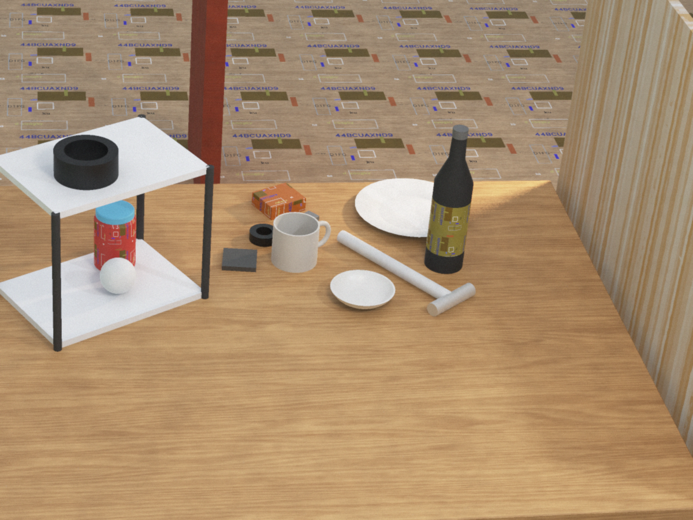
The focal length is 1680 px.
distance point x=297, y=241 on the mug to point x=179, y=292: 25 centimeters
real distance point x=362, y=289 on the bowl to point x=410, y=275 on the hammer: 10 centimeters
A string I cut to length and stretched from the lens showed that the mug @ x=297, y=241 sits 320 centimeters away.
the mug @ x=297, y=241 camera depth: 320 centimeters
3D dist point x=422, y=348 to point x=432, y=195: 33 centimeters
